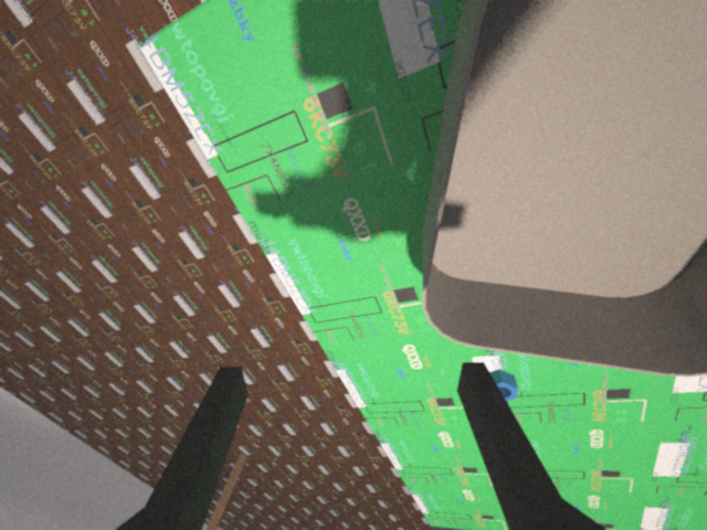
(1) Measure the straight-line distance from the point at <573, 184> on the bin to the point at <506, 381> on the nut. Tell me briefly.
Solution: About 212 millimeters.
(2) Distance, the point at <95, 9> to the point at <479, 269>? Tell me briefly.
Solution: About 1501 millimeters, straight-line.
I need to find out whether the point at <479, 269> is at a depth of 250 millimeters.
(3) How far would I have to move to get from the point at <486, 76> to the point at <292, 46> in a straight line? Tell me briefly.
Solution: My estimate is 125 millimeters.
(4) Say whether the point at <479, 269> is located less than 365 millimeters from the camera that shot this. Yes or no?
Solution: Yes
